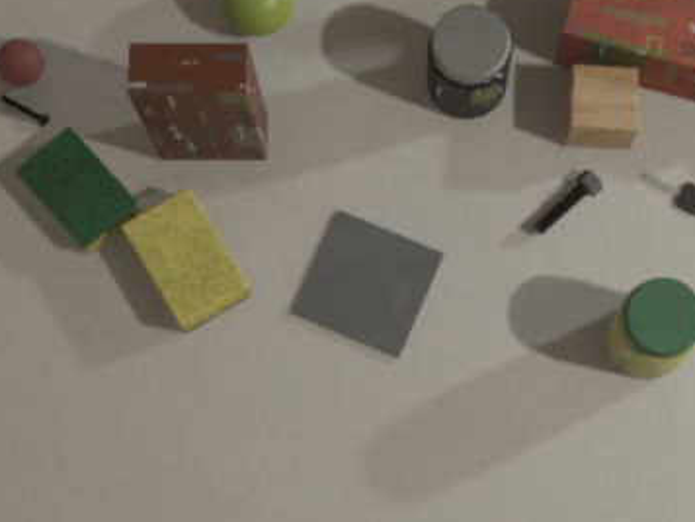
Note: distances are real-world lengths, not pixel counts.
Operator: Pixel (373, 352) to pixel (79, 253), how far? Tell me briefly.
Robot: Just about 0.25 meters.
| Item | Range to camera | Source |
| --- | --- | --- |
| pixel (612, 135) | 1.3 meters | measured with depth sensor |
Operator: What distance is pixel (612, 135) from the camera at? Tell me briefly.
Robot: Depth: 1.3 meters.
